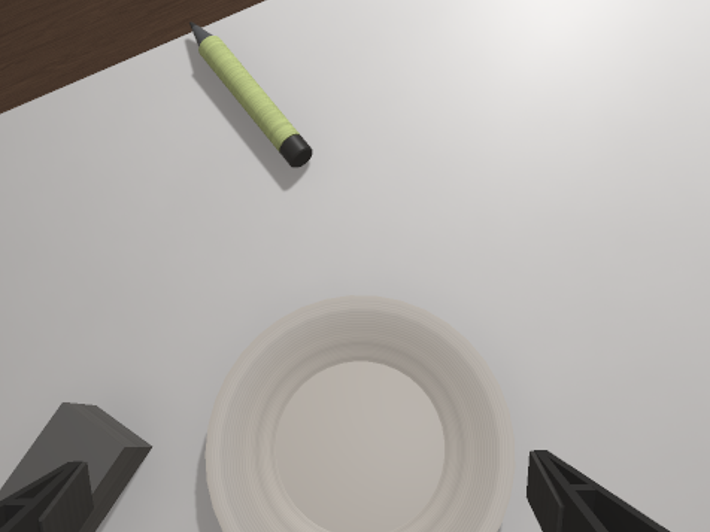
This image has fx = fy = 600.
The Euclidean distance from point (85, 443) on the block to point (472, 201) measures 11 inches.
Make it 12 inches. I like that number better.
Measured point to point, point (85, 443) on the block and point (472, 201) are 11 inches apart.
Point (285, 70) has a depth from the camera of 17 inches.
